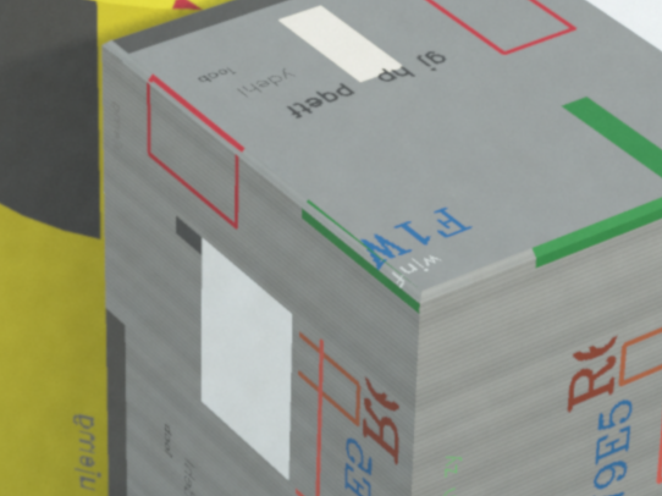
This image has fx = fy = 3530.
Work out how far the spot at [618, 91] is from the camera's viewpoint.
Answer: 38.9 cm
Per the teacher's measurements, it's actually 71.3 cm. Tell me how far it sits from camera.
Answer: 71.3 cm
